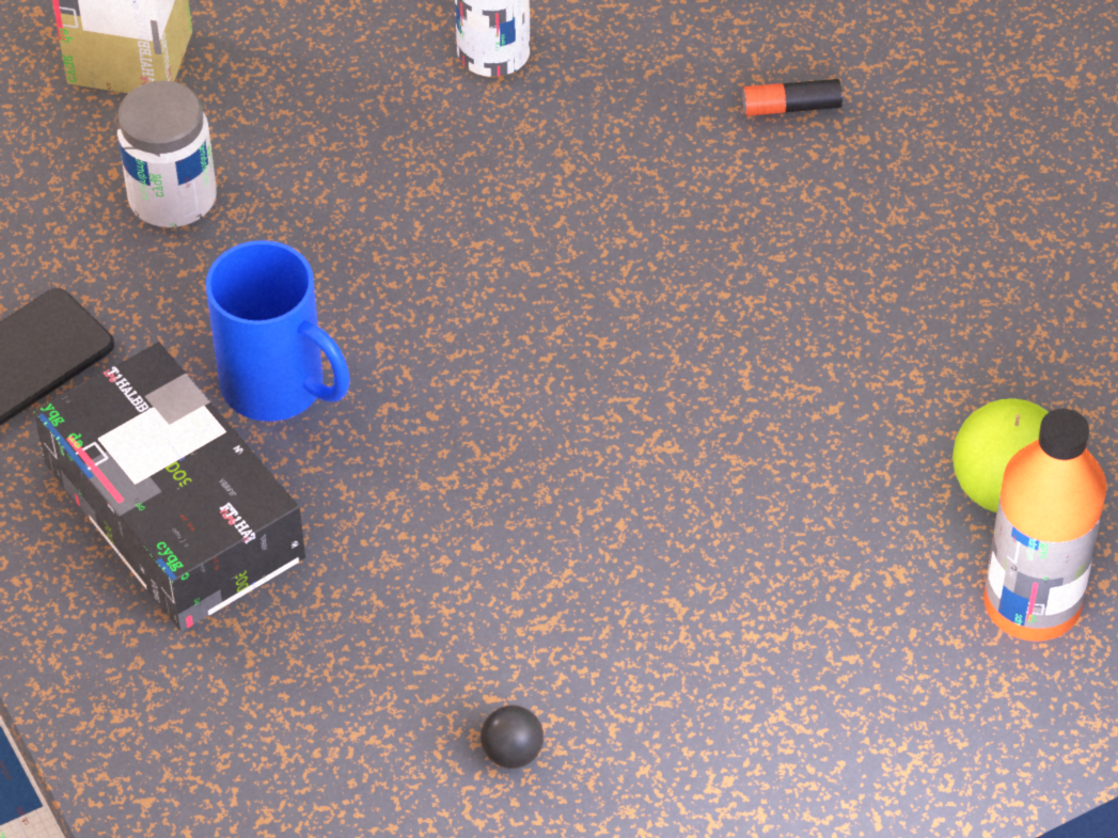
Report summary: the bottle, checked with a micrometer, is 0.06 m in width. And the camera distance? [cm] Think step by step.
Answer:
Actual span = 6.0 cm, as given
Edges: (997, 514), (1097, 534)
Apparent span = sqrt((1097 - 997)**2 + (534 - 514)**2) = 102 px
Focal length ~ 3540 px
Depth = focal length * actual span / apparent span = 3540 * 6.0 / 102 = 208.2 cm
